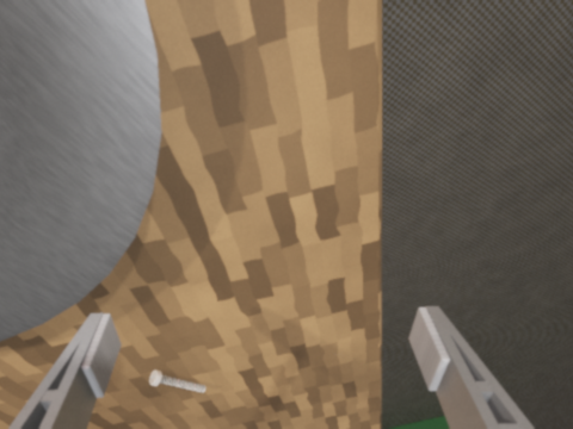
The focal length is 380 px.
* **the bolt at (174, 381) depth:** 0.202 m
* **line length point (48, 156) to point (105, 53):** 0.035 m
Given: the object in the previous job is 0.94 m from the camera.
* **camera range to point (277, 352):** 0.209 m
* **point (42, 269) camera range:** 0.122 m
